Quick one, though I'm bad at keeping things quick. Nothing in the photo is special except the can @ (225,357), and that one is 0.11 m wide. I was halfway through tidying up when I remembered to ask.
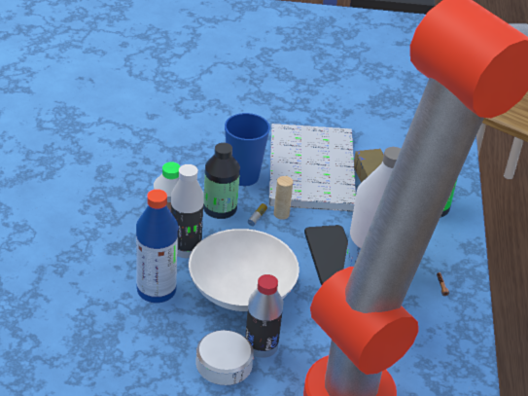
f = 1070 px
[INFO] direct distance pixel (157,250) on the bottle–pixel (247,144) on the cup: 0.43 m
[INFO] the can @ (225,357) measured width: 0.11 m
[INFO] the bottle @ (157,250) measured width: 0.08 m
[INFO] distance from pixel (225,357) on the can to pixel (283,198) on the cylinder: 0.49 m
